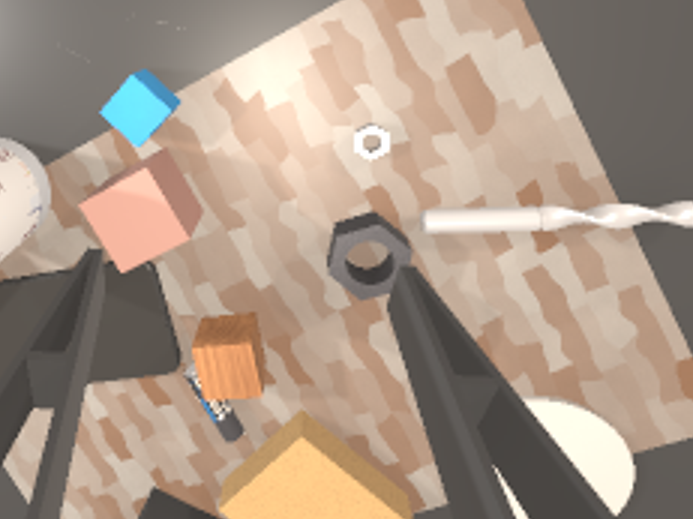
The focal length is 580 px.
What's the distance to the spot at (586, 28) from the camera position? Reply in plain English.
Close to 30.1 cm.
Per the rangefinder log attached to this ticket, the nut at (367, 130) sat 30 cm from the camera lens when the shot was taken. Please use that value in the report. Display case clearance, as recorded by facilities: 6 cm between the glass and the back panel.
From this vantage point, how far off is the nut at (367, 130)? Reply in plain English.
That's 30 cm.
